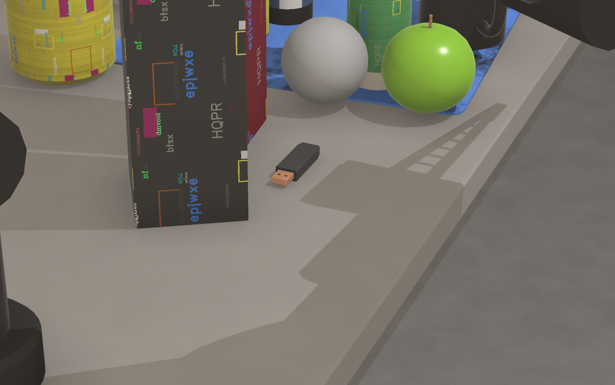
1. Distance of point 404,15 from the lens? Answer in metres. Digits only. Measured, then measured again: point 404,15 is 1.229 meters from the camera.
1.229
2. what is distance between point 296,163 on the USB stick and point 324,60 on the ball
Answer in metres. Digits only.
0.105
